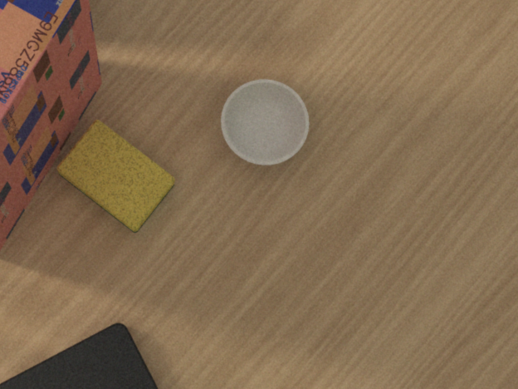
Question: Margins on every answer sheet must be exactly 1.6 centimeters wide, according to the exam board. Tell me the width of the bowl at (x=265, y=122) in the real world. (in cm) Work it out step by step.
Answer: Distance from the camera ≈ 111.5 cm
Edges: (221, 122), (308, 122)
Apparent size = 308 − 221 = 87 px
Focal length ≈ 1220 px
Actual size = distance from the camera × apparent size ÷ focal length = 111.5 × 87 ÷ 1220 = 8.0 cm
